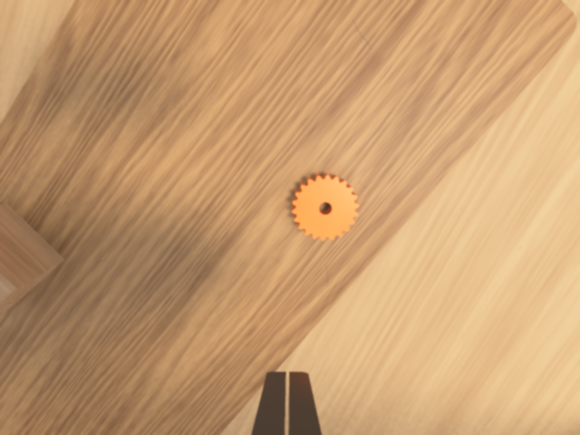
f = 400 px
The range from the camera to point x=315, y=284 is 9.6 in.
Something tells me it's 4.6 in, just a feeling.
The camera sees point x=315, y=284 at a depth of 9.6 in.
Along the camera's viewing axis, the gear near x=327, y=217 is 8.8 in out.
